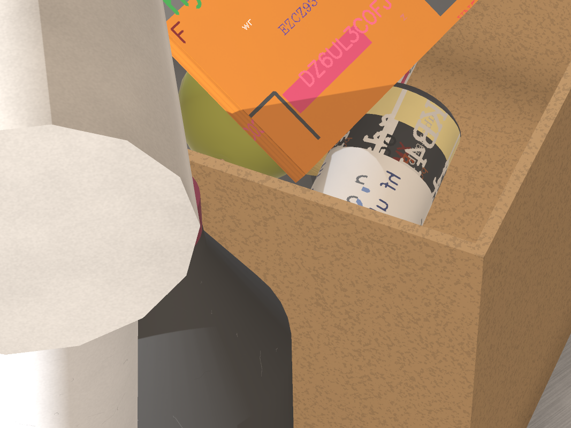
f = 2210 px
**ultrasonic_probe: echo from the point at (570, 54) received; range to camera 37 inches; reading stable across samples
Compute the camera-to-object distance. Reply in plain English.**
The point at (570, 54) sits 37 inches from the camera.

